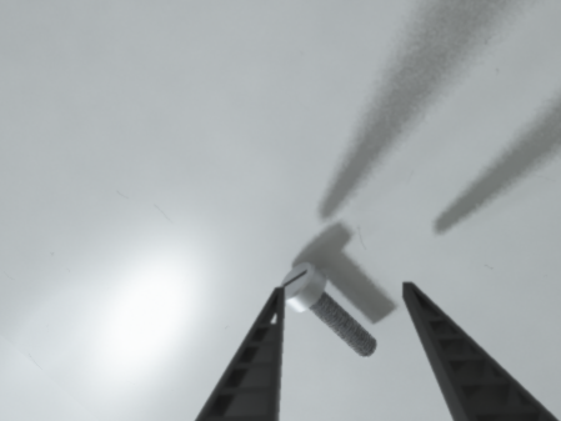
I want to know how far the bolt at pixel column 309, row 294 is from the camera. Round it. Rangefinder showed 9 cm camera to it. The camera is 9 cm from the bolt at pixel column 309, row 294.
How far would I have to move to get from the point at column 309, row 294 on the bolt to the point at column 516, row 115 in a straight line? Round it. It comes to 6 cm.
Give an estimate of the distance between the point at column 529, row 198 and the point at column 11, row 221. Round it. Straight line: 12 cm.
